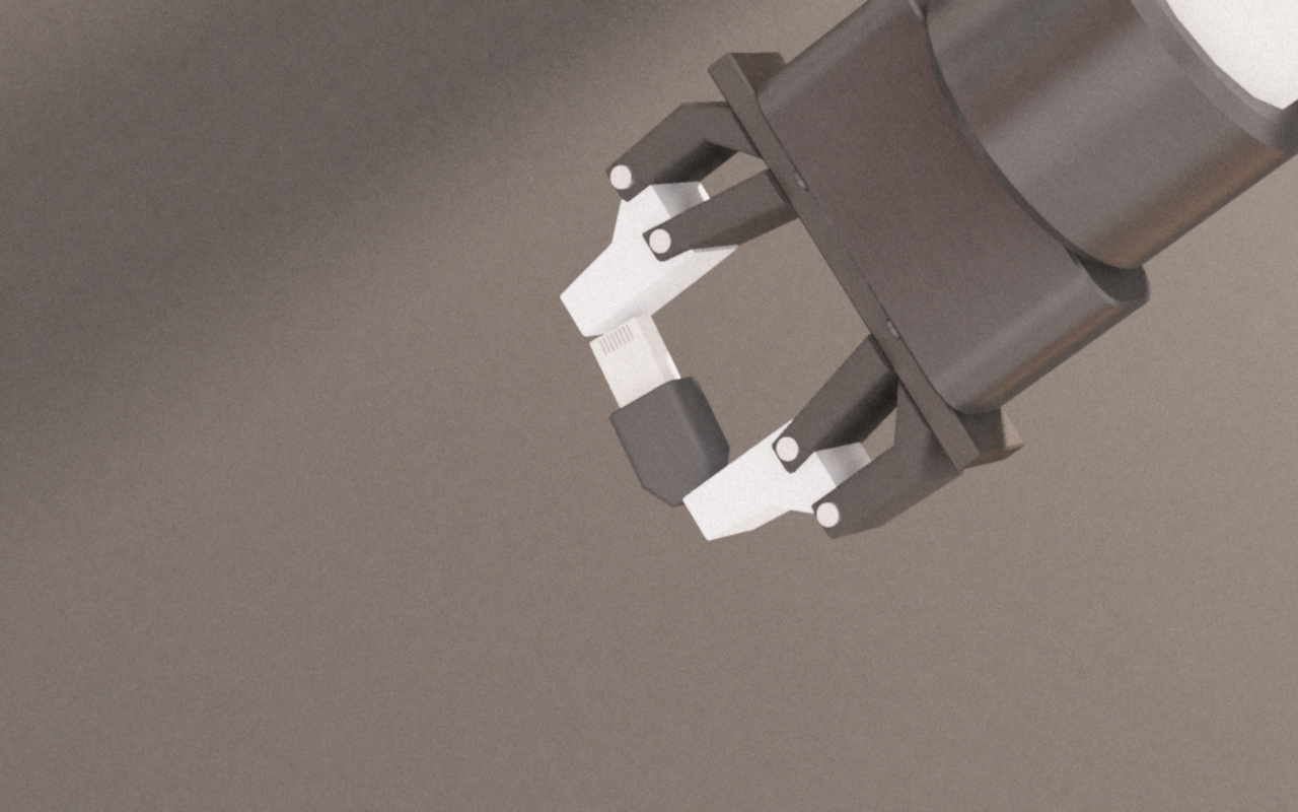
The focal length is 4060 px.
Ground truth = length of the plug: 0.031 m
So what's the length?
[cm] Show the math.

True size = 3.1 cm (given)
No estimate is needed, so the answer is 3.1 cm.
